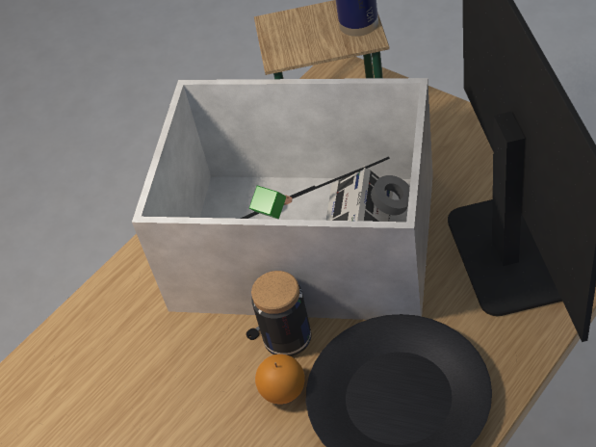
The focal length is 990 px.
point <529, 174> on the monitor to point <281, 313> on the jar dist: 0.39 m.
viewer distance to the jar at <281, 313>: 1.4 m.
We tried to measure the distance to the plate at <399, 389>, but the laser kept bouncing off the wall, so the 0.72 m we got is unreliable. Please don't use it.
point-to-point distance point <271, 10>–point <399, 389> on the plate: 2.1 m.
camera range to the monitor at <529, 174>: 1.35 m.
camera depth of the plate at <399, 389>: 1.41 m.
